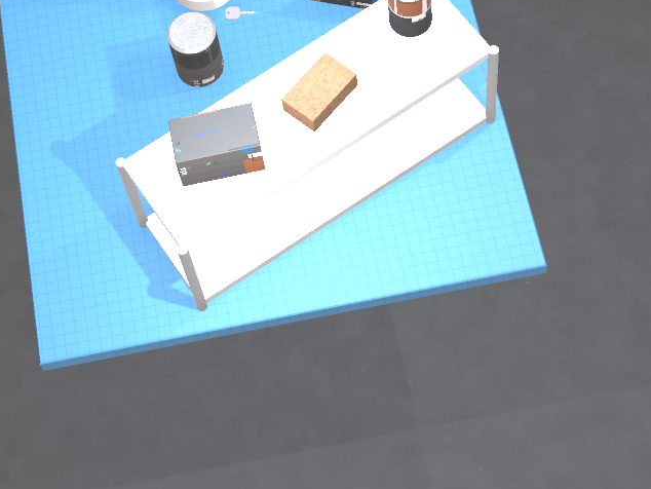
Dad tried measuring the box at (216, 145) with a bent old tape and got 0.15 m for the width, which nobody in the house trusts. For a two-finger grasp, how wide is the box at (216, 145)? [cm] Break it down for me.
Distance ≈ 218.0 cm
Edges: (173, 153), (258, 136)
Span in pixels = √((258 - 173)² + (153 - 136)²) = 87 px
Focal length ≈ 1650 px
Physical span = distance × span in pixels / focal length = 218.0 × 87 / 1650 = 11.5 cm
